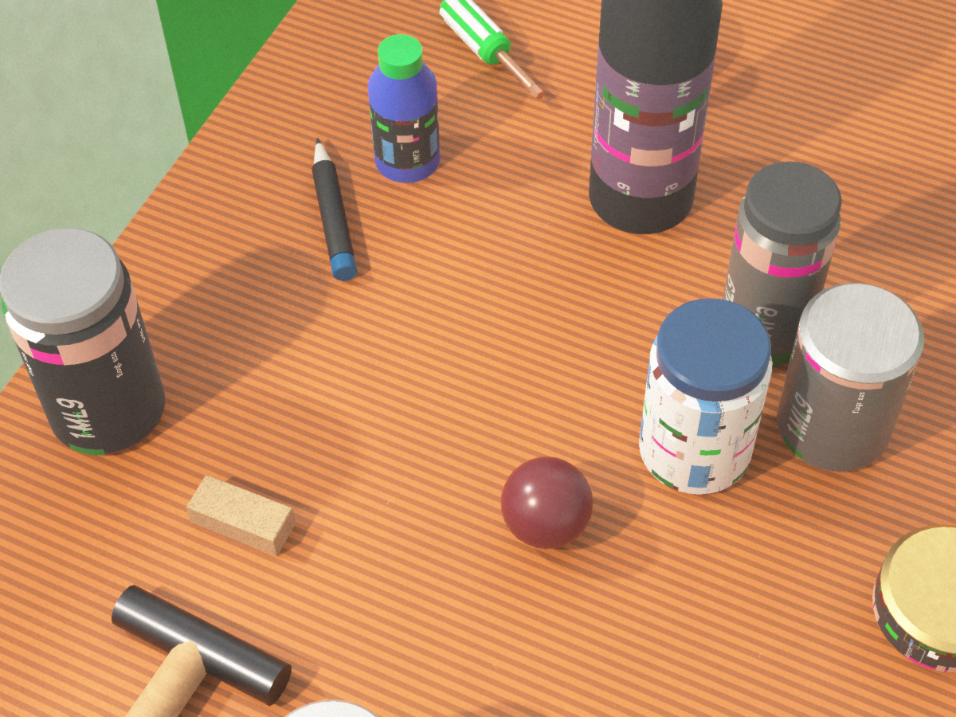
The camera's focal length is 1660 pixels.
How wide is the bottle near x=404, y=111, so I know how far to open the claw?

5 centimetres

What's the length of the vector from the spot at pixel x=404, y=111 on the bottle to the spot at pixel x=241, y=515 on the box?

31 centimetres

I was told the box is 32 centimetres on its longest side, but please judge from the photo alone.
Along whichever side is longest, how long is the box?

6 centimetres

